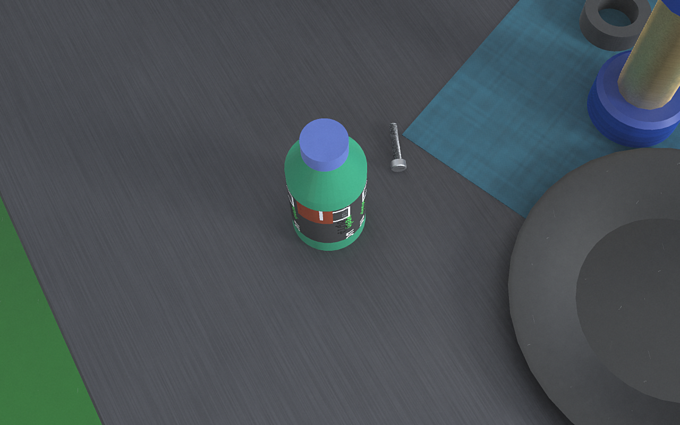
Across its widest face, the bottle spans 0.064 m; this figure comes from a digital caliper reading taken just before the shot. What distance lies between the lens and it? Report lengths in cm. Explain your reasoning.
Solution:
Actual size = 6.4 cm, as given
Edges: (286, 184), (366, 184)
Apparent size = 366 - 286 = 80 px
Focal length ≈ 840 px
Depth = focal length * actual size / apparent size = 840 * 6.4 / 80 = 67.2 cm
